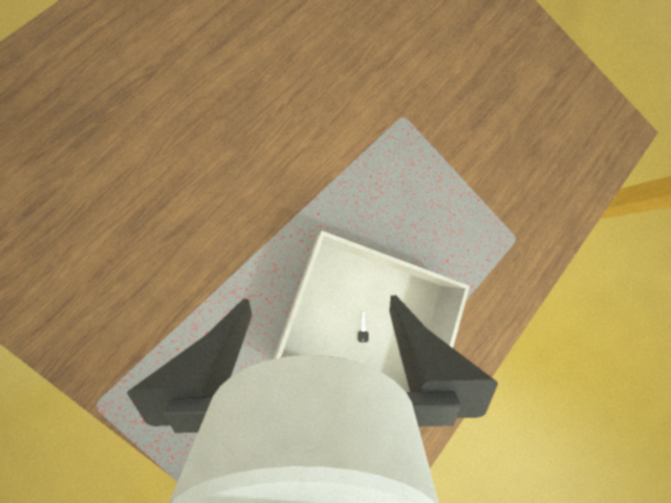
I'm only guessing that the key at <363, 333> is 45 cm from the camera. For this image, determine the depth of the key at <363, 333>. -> Estimated at 44.8 cm.
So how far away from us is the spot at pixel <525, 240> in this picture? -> The spot at pixel <525, 240> sits about 52.4 cm away.
